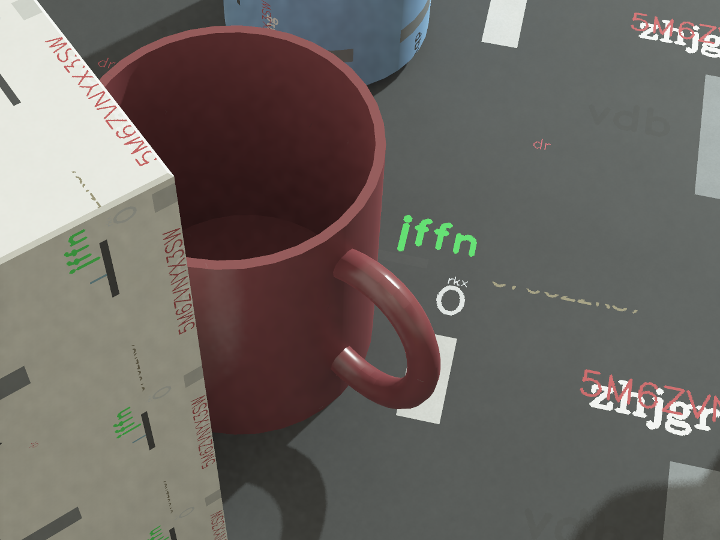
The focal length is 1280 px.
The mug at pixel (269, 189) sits 0.46 meters from the camera.
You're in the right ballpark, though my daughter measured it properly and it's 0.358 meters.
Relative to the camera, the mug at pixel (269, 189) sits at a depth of 0.358 meters.
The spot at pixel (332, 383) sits 0.331 meters from the camera.
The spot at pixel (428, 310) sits 0.356 meters from the camera.
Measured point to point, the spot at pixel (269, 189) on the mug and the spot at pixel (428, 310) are 0.056 meters apart.
